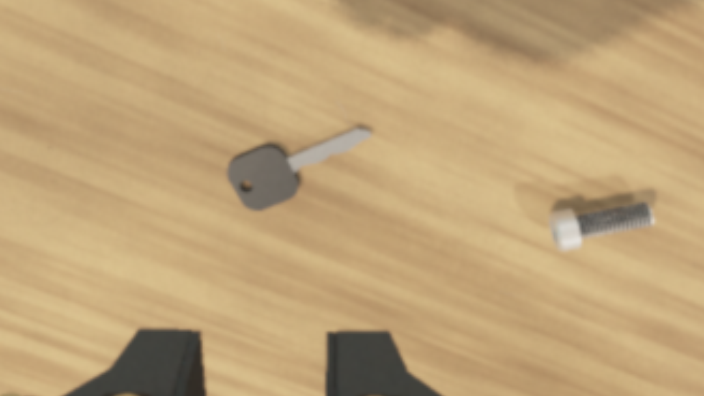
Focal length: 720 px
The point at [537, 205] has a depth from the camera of 9in.
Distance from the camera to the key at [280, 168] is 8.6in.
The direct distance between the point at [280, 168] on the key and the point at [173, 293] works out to 2.4in.
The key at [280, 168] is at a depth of 8.6in.
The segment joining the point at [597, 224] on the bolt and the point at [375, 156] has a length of 2.8in.
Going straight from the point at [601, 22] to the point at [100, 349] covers 7.7in.
